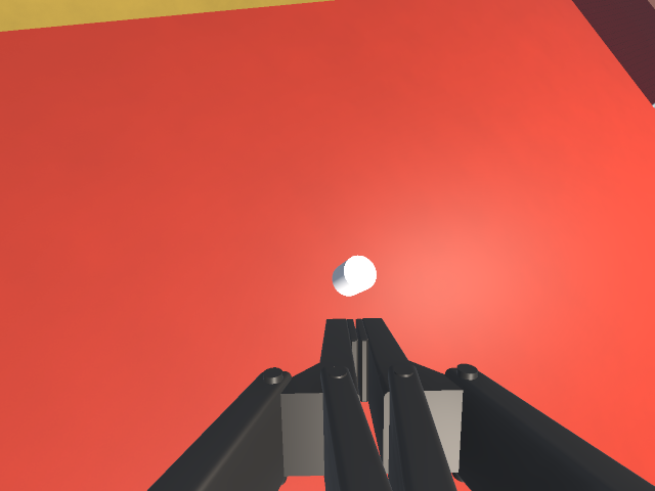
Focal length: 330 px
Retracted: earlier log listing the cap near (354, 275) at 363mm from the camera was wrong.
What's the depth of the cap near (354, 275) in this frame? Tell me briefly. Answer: It's about 205mm away.
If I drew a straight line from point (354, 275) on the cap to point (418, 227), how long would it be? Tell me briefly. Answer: About 87mm, straight-line.
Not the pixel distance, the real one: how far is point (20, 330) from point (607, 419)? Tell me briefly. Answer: Looks like 404mm.
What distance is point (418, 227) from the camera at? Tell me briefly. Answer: Estimated at 262mm.
